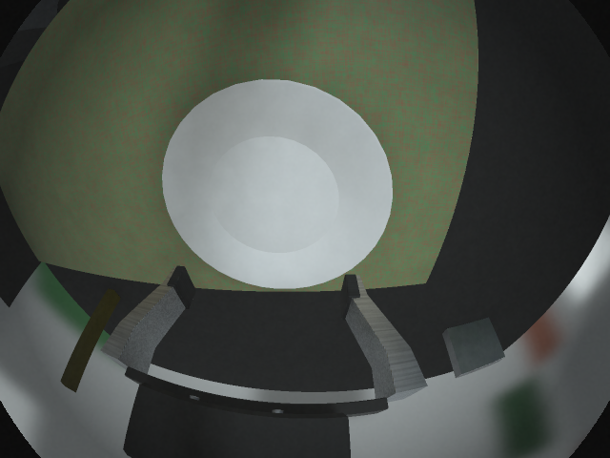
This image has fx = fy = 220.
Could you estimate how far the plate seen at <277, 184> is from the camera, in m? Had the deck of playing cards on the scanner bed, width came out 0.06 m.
Approximately 0.21 m.

